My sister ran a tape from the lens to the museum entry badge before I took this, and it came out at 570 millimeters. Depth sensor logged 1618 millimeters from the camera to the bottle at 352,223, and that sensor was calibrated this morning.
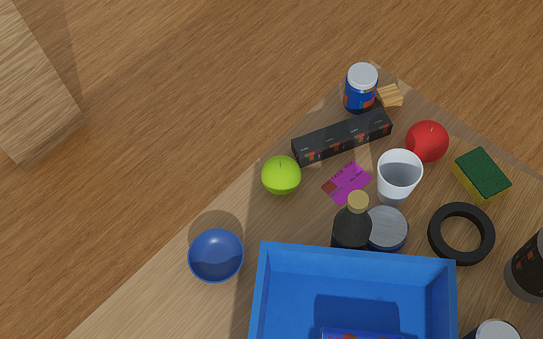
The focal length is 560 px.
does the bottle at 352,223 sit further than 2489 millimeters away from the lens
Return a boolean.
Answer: false
